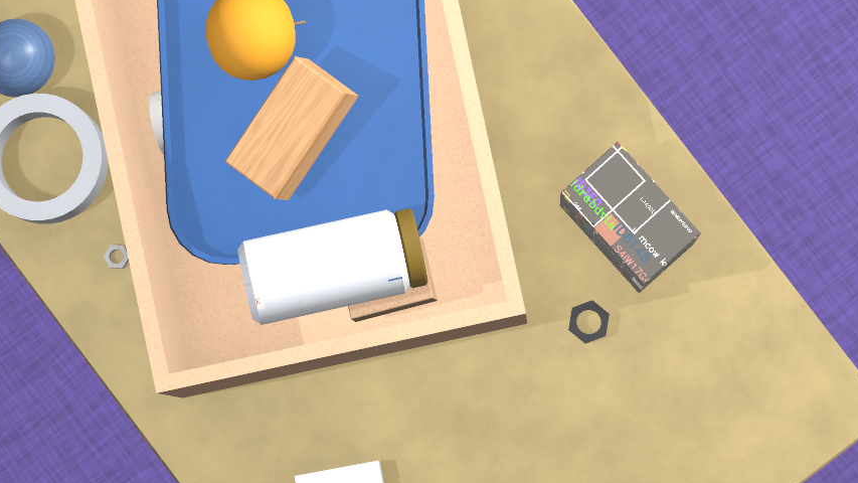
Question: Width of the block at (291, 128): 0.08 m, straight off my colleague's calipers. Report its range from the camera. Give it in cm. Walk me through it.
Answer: Real span ≈ 8.0 cm (from the question)
Edges: (261, 108), (321, 149)
Span in the image = √((321 − 261)² + (149 − 108)²) = 73 px
Focal length ≈ 3780 px
Depth = focal length × real span / span in the image = 3780 × 8.0 / 73 = 414.2 cm
